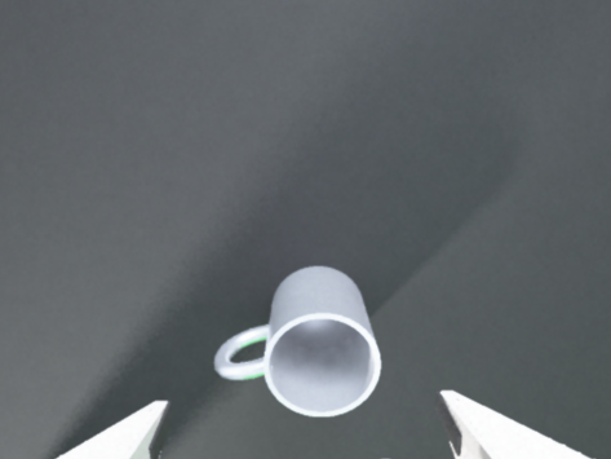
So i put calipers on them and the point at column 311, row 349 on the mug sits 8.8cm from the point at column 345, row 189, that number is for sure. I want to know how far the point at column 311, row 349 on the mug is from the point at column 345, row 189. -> 8.8cm.
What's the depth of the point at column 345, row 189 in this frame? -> 22.6cm.
